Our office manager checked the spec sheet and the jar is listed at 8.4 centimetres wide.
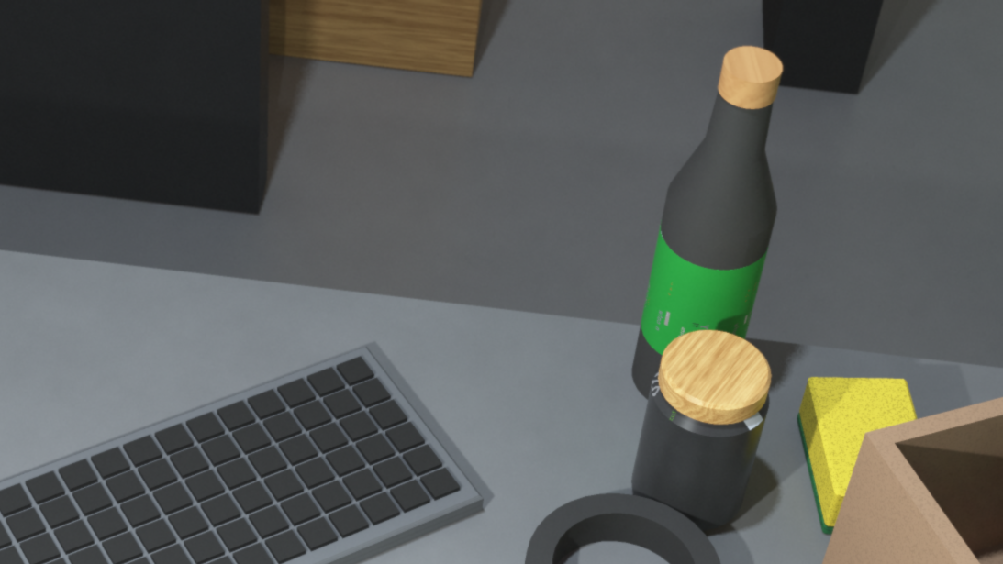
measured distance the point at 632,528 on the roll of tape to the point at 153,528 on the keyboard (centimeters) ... 35.2
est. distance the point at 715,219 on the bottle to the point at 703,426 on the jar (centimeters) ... 15.3
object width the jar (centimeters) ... 8.4
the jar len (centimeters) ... 13.8
